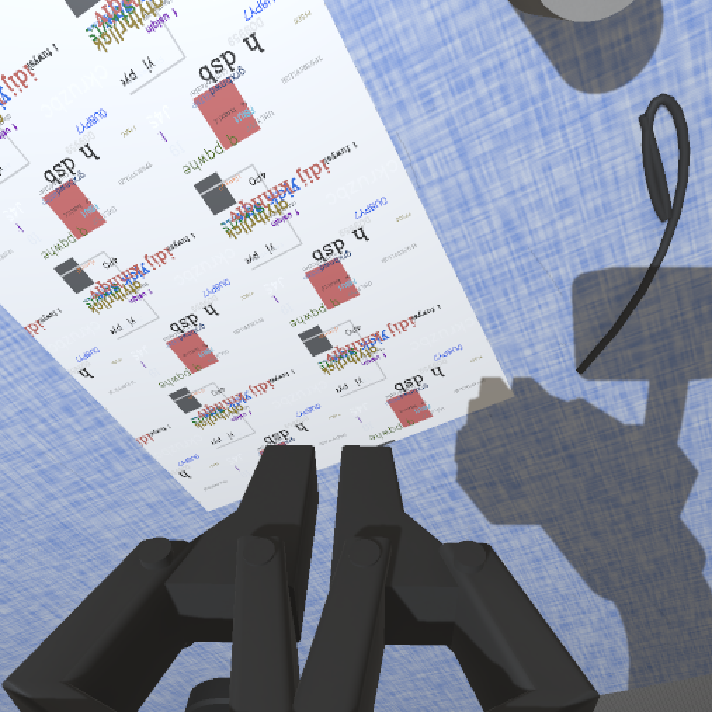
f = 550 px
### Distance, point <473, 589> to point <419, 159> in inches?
approx. 8 inches

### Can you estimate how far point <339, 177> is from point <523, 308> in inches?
approx. 4 inches

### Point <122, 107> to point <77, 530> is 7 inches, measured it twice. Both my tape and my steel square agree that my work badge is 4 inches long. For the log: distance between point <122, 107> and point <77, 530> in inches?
7 inches

